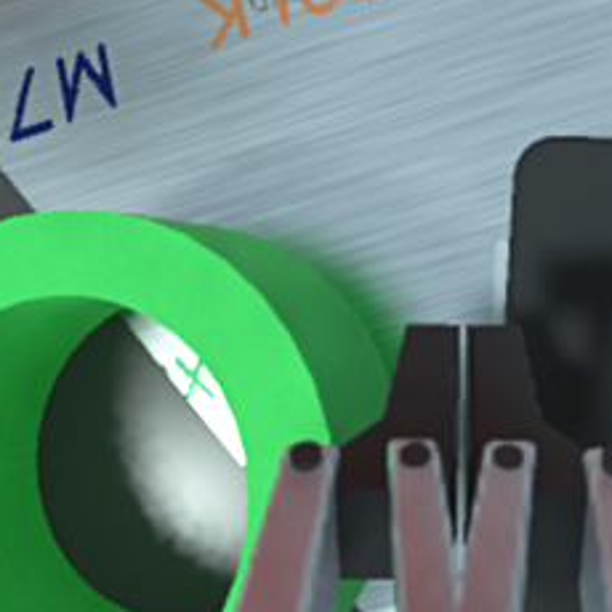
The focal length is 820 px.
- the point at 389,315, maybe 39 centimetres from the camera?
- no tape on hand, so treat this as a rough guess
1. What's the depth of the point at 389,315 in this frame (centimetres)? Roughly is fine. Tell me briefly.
The point at 389,315 is at a depth of 20 centimetres.
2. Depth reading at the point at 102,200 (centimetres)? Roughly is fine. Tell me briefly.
The camera sees the point at 102,200 at a depth of 22 centimetres.
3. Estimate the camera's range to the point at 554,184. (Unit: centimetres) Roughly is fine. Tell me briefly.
The camera is separated from the point at 554,184 by 18 centimetres.
